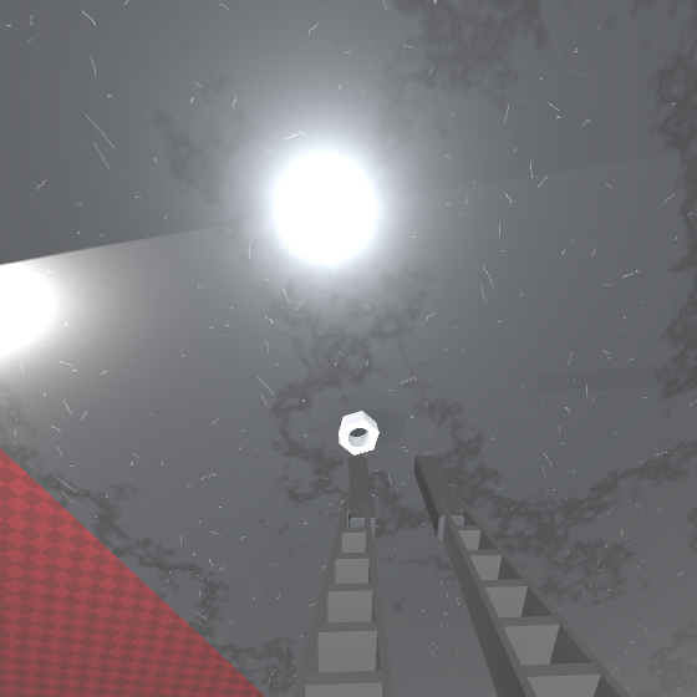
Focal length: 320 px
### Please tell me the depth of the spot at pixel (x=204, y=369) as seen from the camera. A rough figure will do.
approx. 22cm

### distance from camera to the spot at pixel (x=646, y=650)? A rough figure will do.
approx. 37cm

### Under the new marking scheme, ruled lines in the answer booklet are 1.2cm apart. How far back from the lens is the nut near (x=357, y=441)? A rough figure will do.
approx. 24cm

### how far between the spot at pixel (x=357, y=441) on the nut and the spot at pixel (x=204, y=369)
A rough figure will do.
approx. 12cm

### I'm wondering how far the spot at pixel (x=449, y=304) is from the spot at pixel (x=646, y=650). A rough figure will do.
approx. 49cm

